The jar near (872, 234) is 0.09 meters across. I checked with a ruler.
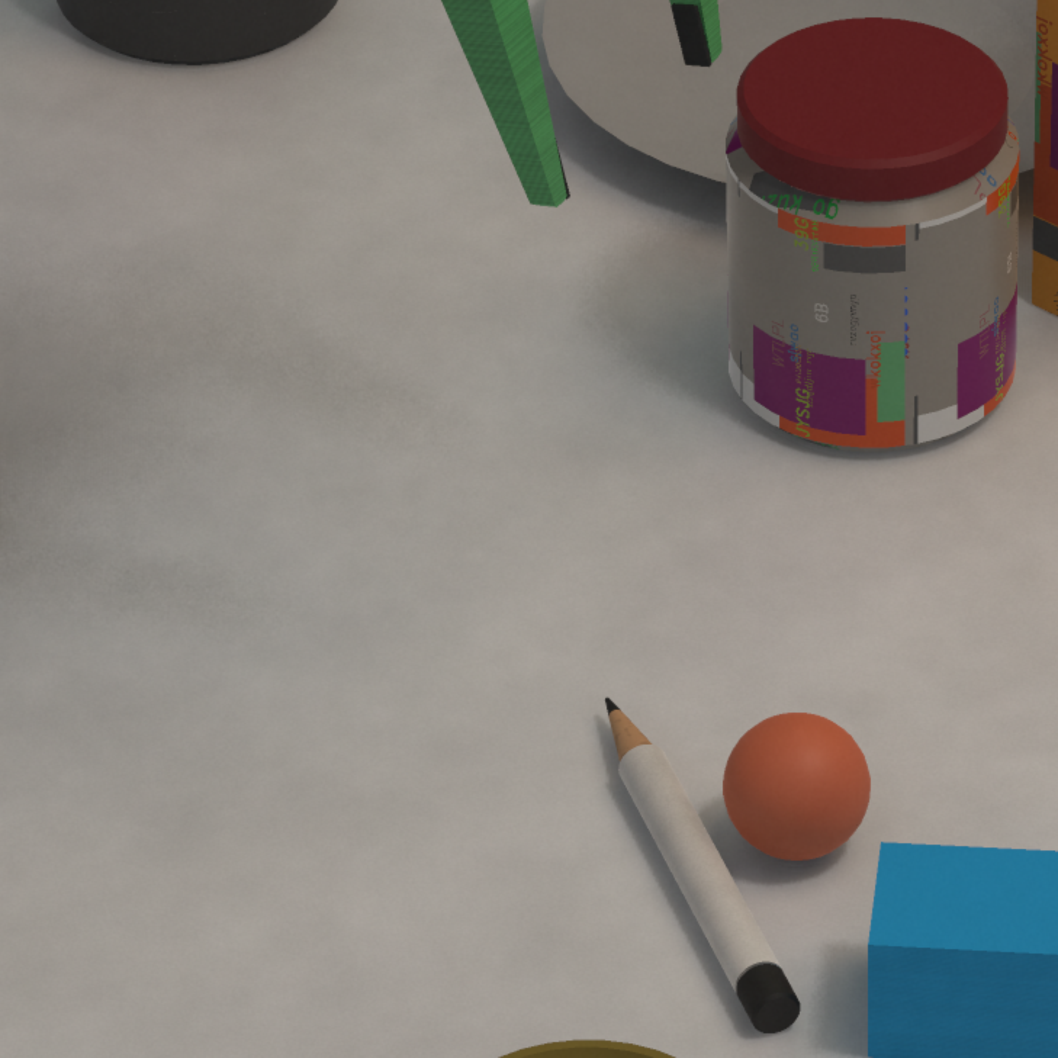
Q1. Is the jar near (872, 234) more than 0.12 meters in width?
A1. nope

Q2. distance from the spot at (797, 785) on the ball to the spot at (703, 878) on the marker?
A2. 0.04 meters

